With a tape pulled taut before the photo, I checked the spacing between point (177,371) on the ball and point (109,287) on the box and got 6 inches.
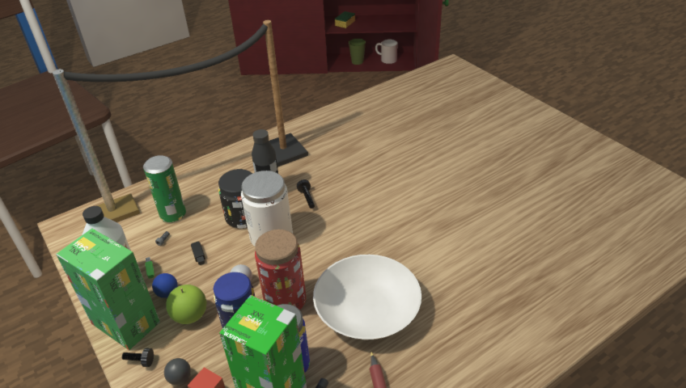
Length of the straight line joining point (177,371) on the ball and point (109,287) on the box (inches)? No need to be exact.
Straight line: 6 inches.
